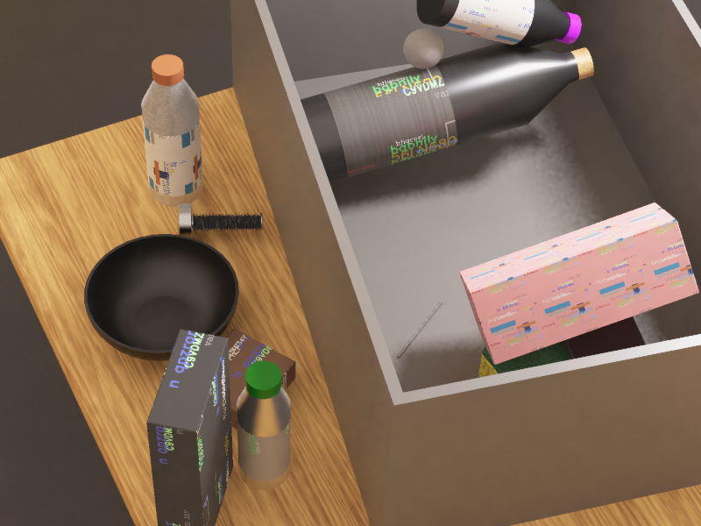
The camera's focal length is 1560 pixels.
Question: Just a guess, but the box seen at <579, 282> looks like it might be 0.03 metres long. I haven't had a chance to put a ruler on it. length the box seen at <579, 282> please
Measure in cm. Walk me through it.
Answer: Depth ≈ 137.1 cm
Opposite edges: (475, 318), (684, 245)
Span in the image = √((684 − 475)² + (318 − 245)²) = 221 px
True span = depth × span in the image ÷ focal length = 137.1 × 221 ÷ 1560 = 19.4 cm
